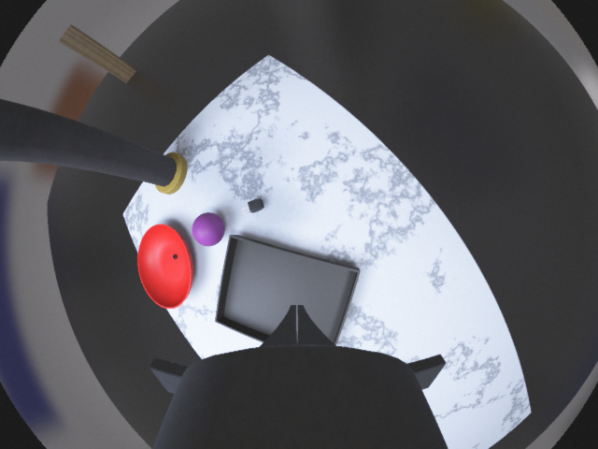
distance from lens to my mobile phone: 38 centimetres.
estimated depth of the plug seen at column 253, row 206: 32.8 centimetres
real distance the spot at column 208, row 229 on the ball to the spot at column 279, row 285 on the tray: 14.2 centimetres
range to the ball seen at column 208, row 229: 30.3 centimetres
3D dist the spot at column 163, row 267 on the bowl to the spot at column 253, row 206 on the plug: 25.2 centimetres
